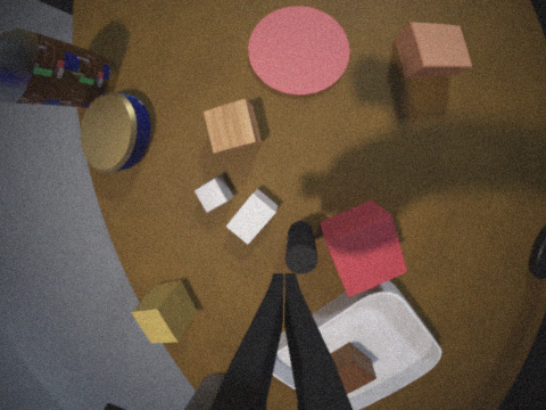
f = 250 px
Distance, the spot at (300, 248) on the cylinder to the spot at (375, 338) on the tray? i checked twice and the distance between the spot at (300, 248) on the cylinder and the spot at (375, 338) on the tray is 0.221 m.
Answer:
0.221 m
